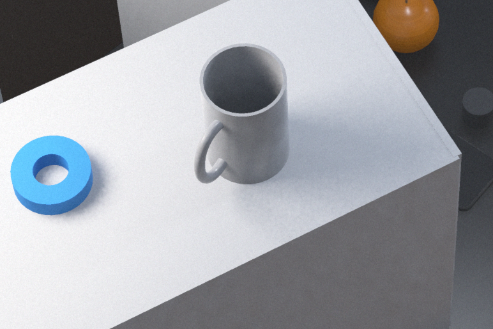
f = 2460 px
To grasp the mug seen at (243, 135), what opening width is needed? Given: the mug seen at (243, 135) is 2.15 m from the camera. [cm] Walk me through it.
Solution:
Depth = 215.0 cm (your figure)
Edge pixels: (202, 113), (288, 114)
Size in the image = √((288 − 202)² + (114 − 113)²) = 86 px
Real size = depth × size in the image / focal length = 215.0 × 86 / 2460 = 7.5 cm
